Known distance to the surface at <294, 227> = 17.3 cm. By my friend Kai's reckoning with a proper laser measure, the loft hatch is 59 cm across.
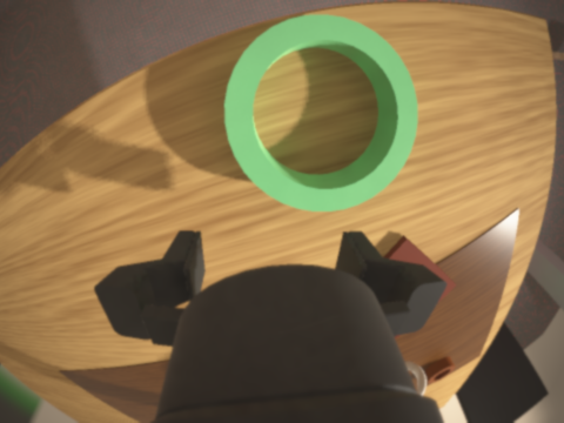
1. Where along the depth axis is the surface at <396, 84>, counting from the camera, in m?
about 0.114 meters
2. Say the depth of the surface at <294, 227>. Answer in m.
0.173 meters
